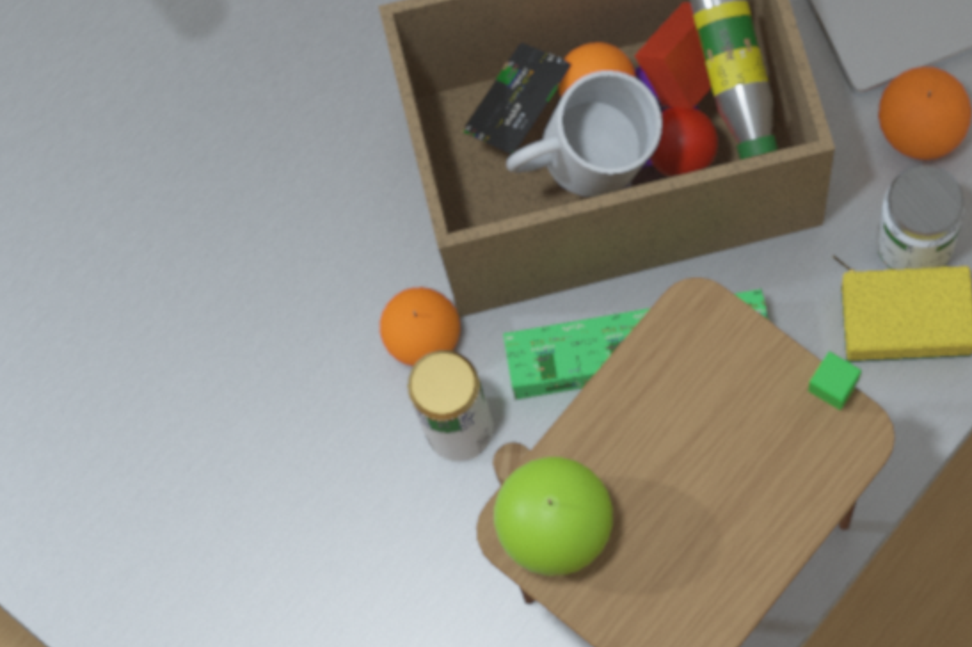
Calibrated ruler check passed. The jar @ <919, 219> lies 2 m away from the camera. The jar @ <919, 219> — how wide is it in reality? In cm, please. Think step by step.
Depth: about 200.0 cm, as given
Edges: (880, 217), (962, 217)
Apparent size = 962 - 880 = 82 px
Focal length: about 2420 px
Physical size = depth * apparent size / focal length = 200.0 * 82 / 2420 = 6.8 cm
